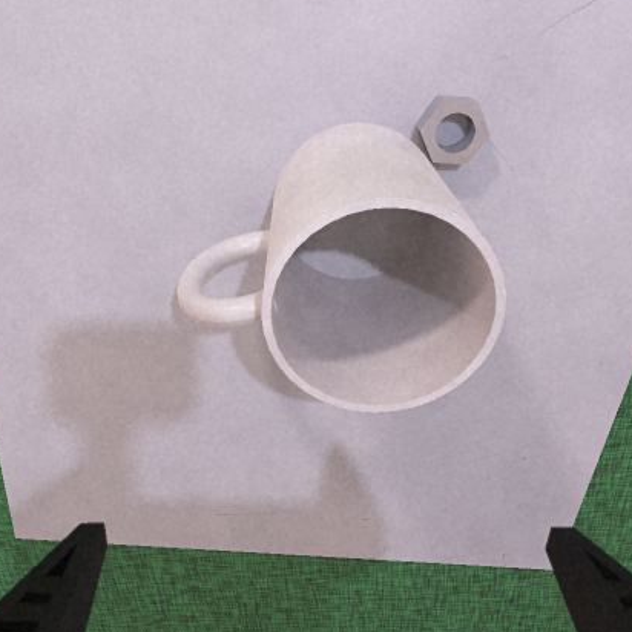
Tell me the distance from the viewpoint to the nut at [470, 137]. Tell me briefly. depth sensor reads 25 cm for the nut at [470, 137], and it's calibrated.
That's given as 25 cm.
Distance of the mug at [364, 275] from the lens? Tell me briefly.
That's 28.3 cm.
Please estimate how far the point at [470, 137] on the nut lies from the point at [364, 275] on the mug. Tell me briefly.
It comes to 7.4 cm.
